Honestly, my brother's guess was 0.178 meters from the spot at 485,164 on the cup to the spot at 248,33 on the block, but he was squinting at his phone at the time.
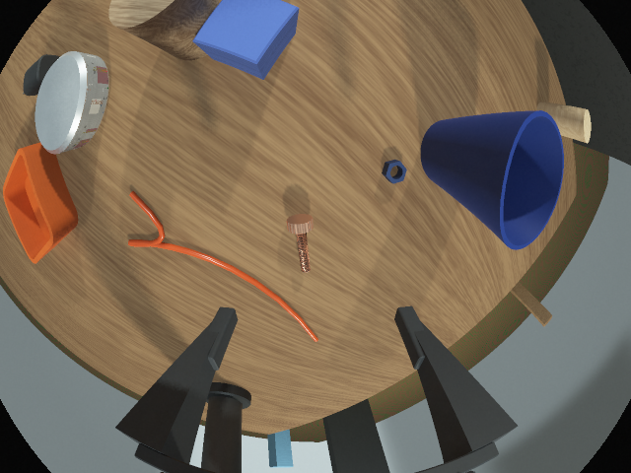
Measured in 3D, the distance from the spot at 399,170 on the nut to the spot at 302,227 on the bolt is 0.087 meters.
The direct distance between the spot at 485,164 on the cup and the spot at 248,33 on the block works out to 0.135 meters.
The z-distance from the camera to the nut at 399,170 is 0.157 meters.
